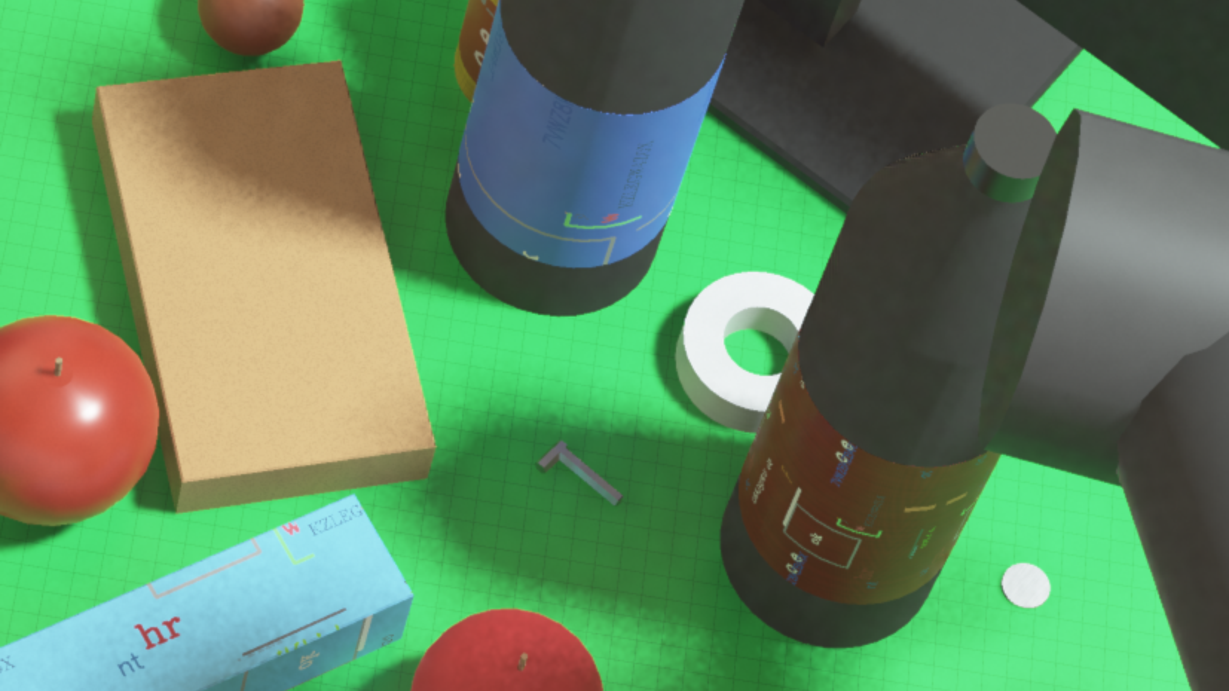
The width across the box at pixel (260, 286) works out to 0.1m.
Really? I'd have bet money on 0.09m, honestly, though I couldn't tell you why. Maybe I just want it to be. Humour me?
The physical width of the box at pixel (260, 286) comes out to 0.1m.
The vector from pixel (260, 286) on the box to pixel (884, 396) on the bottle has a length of 0.29m.
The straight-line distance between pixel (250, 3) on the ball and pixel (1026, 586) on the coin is 0.39m.
